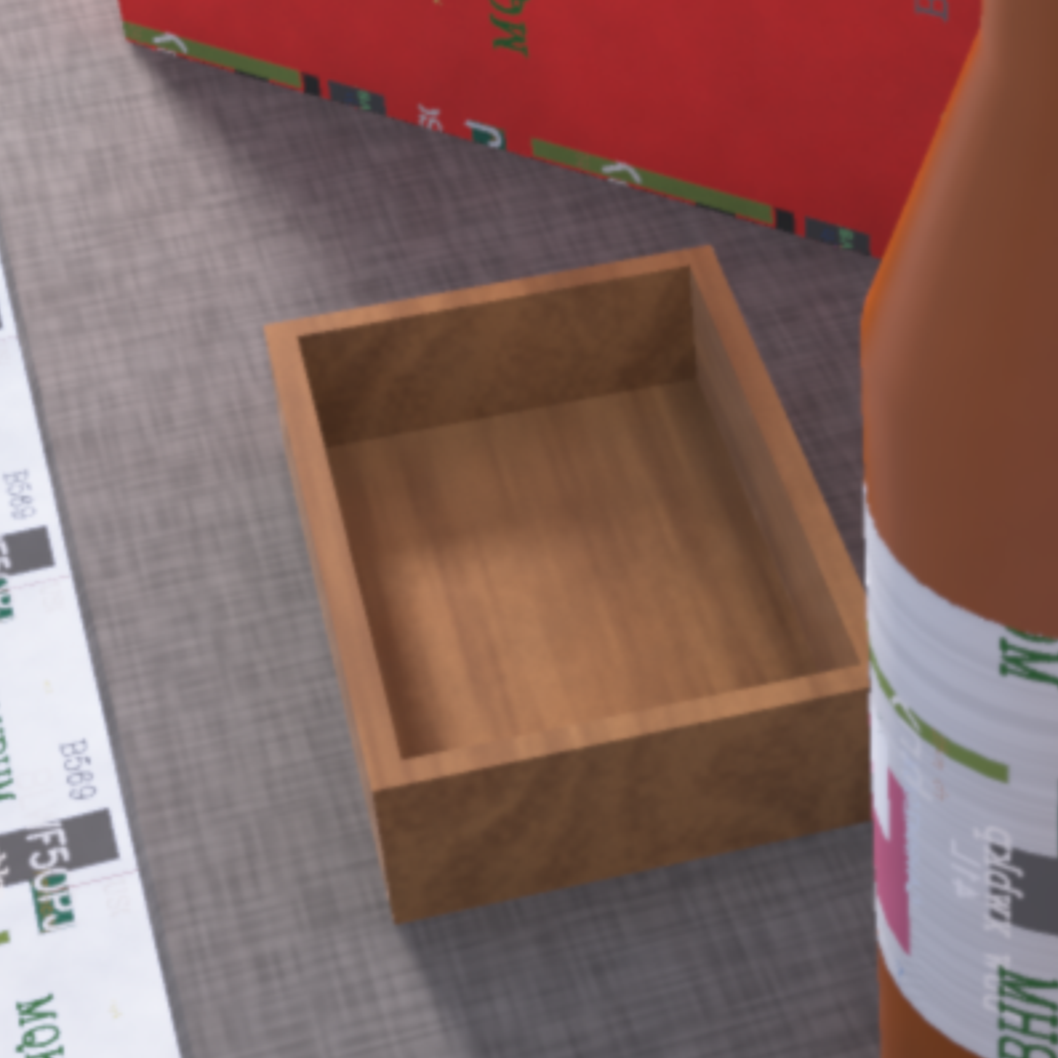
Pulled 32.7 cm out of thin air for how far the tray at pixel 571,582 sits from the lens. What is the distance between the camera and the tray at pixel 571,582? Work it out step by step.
Real size ≈ 8.3 cm
Endpoints: (326, 626), (831, 516)
Size in pixels = √((831 - 326)² + (626 - 516)²) = 517 px
Focal length ≈ 3140 px
Depth = focal length · real size / size in pixels = 3140 · 8.3 / 517 = 50.4 cm
